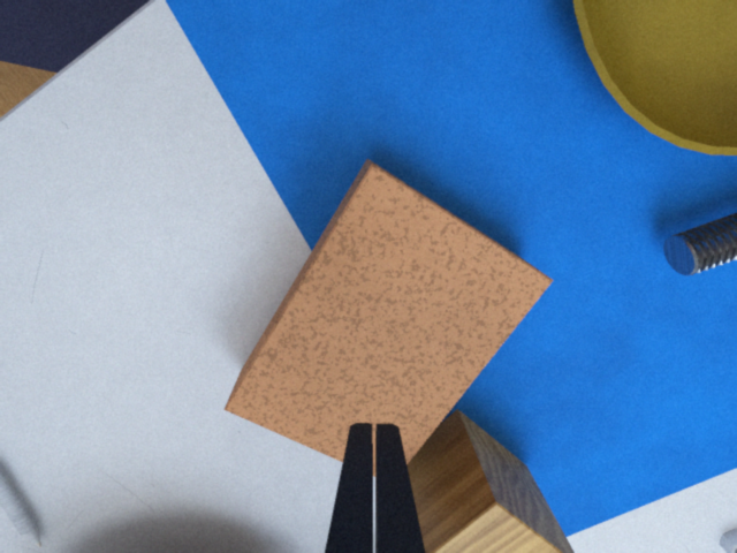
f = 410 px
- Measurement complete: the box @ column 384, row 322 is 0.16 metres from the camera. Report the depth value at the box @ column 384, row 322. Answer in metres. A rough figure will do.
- The z-distance from the camera to the box @ column 384, row 322 is 0.16 metres.
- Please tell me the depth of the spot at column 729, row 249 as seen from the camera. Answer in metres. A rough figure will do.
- The depth of the spot at column 729, row 249 is 0.16 metres.
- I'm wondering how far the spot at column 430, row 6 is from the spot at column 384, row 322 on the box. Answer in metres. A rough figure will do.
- The Euclidean distance from the spot at column 384, row 322 on the box to the spot at column 430, row 6 measures 0.12 metres.
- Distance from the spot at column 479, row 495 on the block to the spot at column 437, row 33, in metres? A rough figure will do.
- Straight-line distance, the spot at column 479, row 495 on the block to the spot at column 437, row 33: 0.18 metres.
